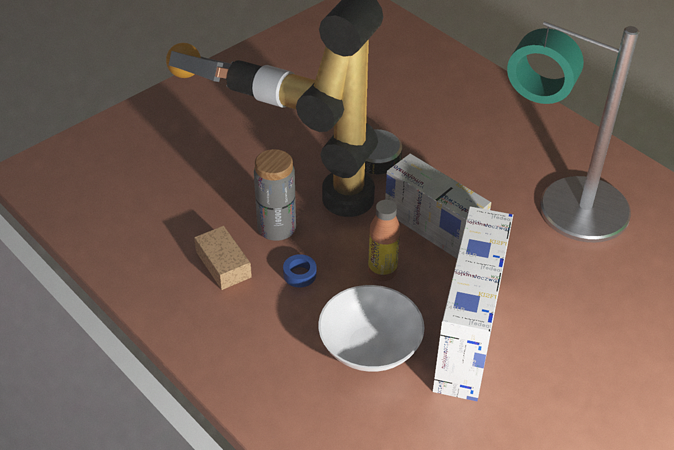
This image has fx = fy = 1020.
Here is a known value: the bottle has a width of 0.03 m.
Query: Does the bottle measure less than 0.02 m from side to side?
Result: no
